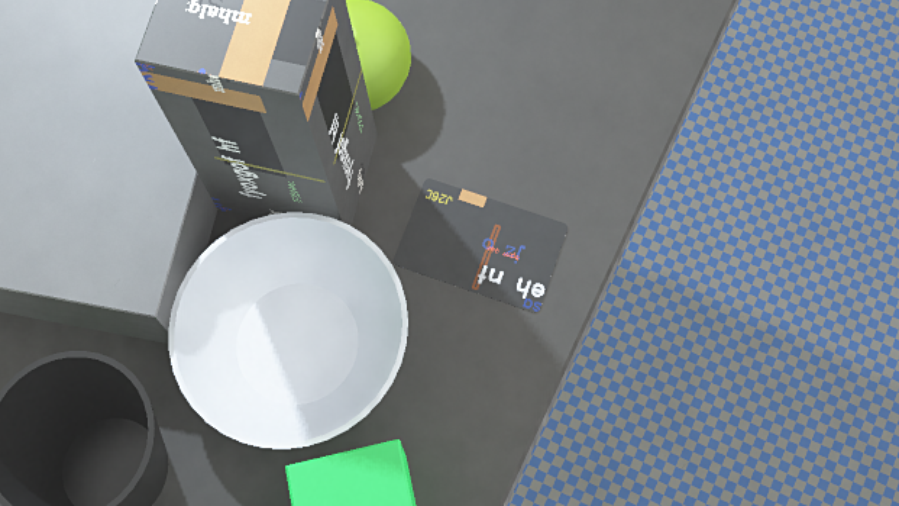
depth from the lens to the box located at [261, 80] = 26.6 inches.
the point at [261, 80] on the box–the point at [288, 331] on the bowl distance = 8.3 inches.
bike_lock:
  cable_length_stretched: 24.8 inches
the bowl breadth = 4.9 inches.
